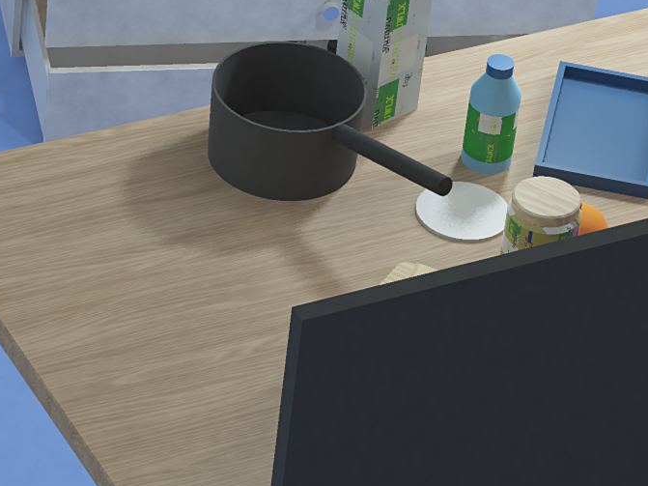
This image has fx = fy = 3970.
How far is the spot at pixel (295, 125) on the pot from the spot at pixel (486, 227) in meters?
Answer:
0.26 metres
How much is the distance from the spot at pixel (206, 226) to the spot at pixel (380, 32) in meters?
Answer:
0.3 metres
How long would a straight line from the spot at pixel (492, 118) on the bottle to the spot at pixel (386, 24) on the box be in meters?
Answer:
0.15 metres
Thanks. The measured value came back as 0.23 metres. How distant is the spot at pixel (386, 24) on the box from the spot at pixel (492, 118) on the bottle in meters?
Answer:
0.23 metres
